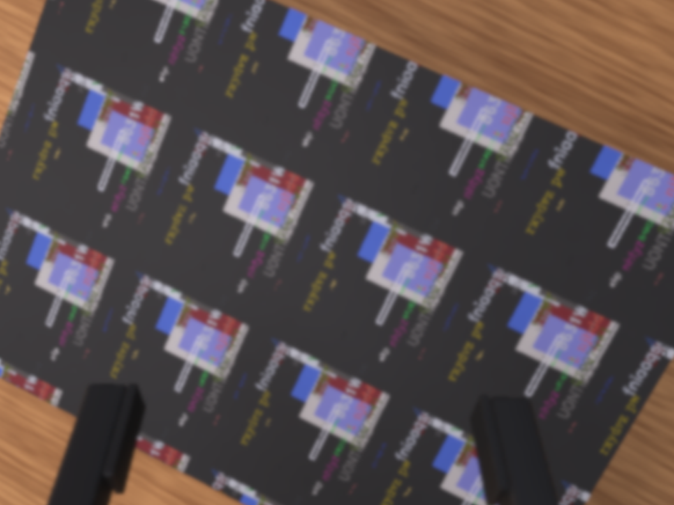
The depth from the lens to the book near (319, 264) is 193 millimetres.
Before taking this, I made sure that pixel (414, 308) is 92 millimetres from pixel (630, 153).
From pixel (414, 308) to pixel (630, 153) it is 92 millimetres.
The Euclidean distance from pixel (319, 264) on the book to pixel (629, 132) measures 113 millimetres.
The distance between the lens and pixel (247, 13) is 177 millimetres.
